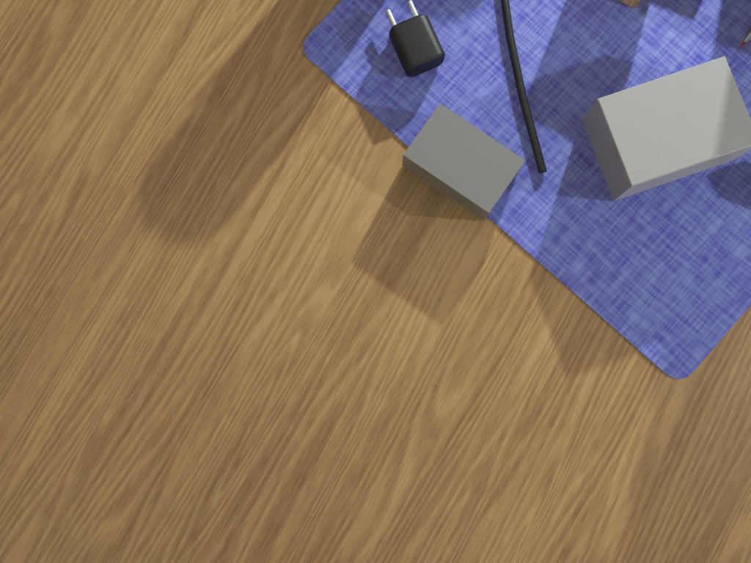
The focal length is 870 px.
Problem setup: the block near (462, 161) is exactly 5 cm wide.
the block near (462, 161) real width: 5 cm
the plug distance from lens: 61.3 cm
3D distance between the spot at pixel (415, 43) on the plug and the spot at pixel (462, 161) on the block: 9.2 cm
